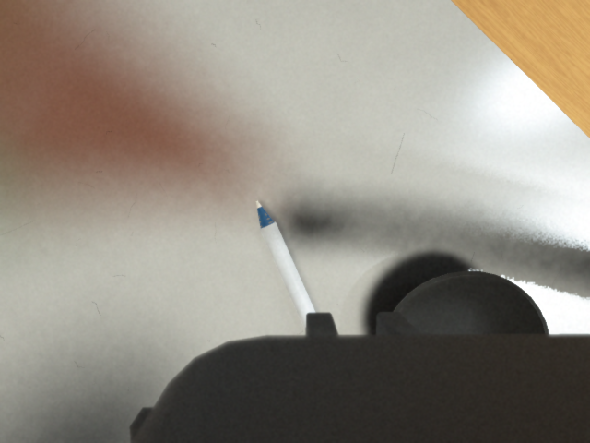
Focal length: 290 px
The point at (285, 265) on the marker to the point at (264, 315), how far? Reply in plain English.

Straight-line distance, the point at (285, 265) on the marker to the point at (264, 315): 53 mm.

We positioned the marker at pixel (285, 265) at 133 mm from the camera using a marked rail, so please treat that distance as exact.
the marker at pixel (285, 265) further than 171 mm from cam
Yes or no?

no

